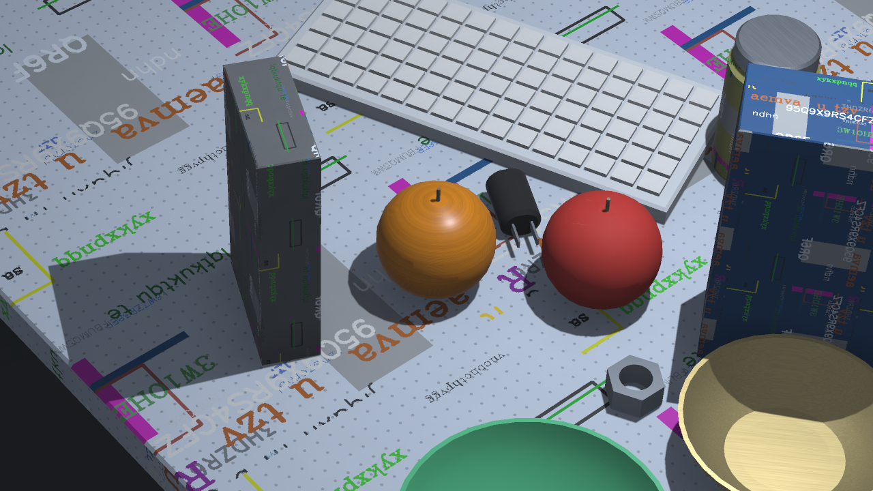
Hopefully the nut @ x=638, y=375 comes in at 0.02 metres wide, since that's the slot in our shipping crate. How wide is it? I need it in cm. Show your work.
Distance ≈ 136.1 cm
Edge pixels: (606, 377), (663, 395)
Size in the image = √((663 − 606)² + (395 − 377)²) = 60 px
Focal length ≈ 2230 px
Real size = distance × size in the image ÷ focal length = 136.1 × 60 ÷ 2230 = 3.7 cm
